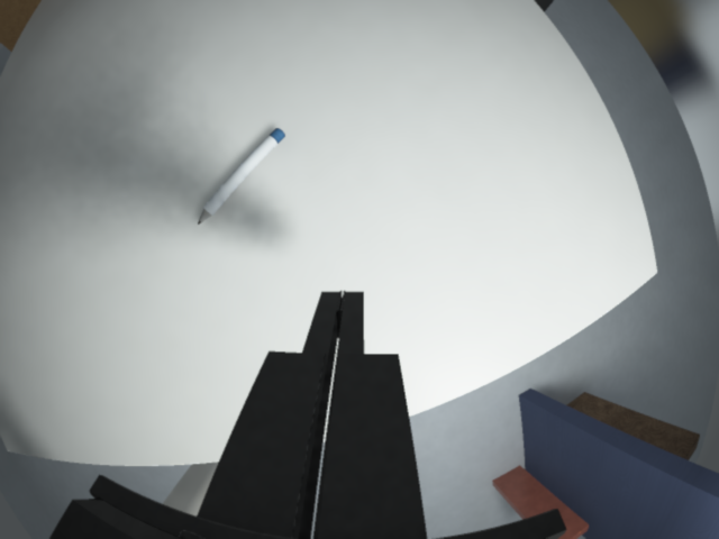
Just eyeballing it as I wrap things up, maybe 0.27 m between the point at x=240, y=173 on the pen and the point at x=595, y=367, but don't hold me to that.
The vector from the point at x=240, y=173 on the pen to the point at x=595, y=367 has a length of 1.804 m.
